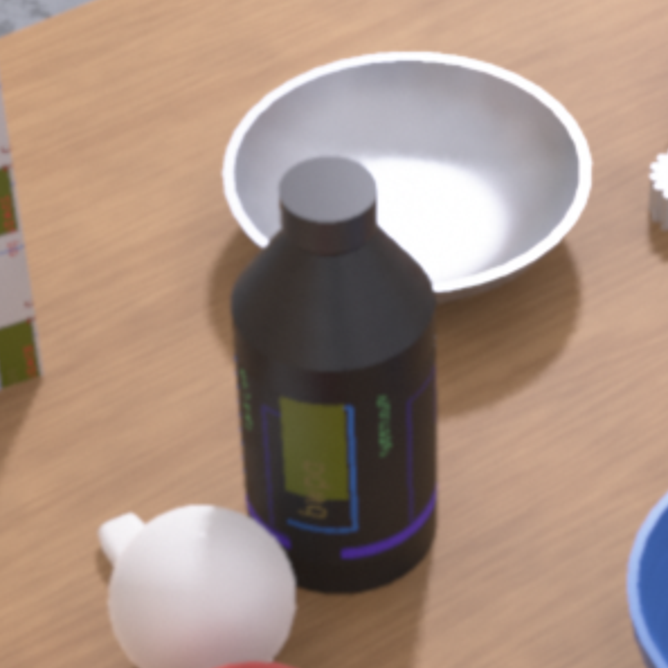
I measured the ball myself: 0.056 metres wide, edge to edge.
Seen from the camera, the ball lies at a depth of 0.822 metres.
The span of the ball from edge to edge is 0.056 metres.
